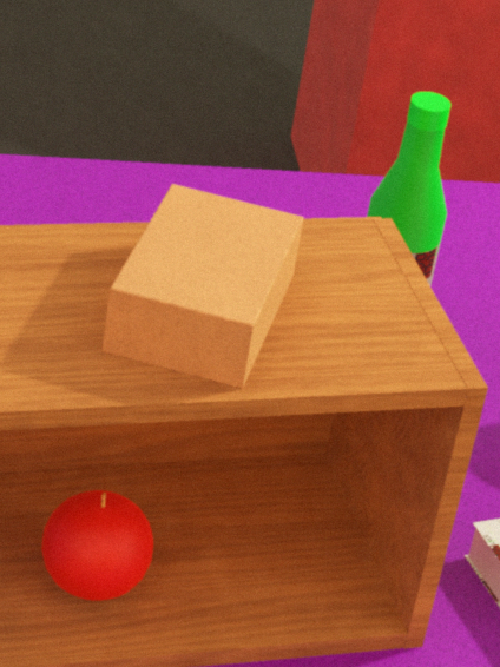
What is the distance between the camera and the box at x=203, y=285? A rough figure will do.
1.2 m.
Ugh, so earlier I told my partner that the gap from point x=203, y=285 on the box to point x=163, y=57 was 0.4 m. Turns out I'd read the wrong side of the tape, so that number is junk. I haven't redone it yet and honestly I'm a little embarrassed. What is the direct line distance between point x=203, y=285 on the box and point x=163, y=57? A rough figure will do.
2.4 m.
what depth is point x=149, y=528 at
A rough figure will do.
1.3 m.
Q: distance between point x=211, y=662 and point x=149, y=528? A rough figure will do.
0.1 m.
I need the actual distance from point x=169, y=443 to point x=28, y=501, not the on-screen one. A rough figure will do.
0.1 m.
